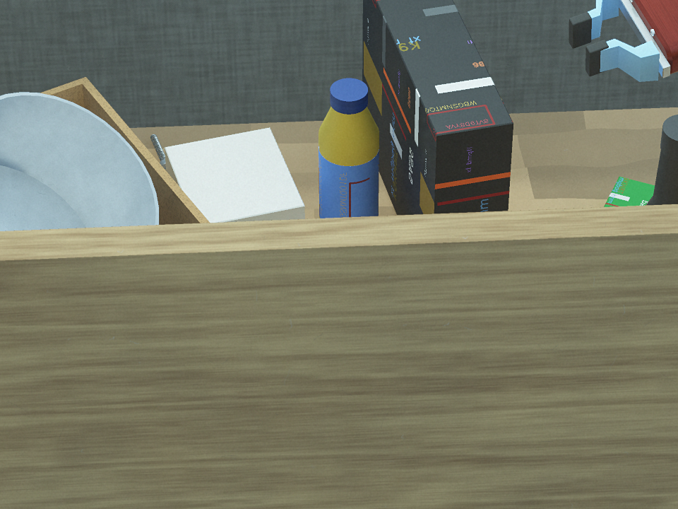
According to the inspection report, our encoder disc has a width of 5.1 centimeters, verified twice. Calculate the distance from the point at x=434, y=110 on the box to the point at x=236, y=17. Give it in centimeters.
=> 50.9
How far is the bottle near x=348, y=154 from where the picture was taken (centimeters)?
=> 184
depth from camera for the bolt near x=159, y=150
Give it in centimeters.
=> 198.6
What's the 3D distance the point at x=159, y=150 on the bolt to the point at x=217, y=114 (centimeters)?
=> 33
